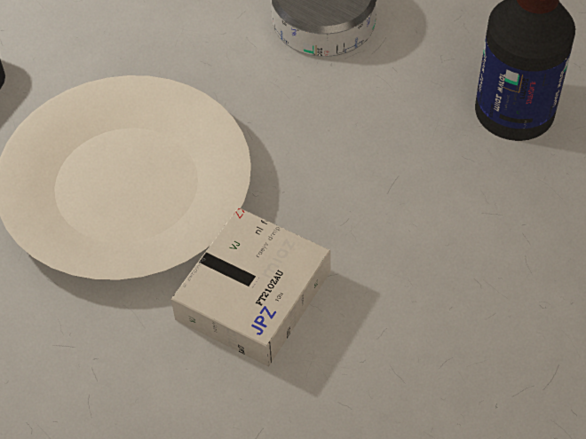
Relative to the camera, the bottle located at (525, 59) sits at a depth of 0.84m.
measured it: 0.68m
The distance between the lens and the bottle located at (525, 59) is 0.68m.
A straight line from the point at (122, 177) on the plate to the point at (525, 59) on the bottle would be 0.25m long.
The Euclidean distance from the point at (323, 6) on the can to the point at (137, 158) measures 0.15m.
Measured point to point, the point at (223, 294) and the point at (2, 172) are 0.16m apart.
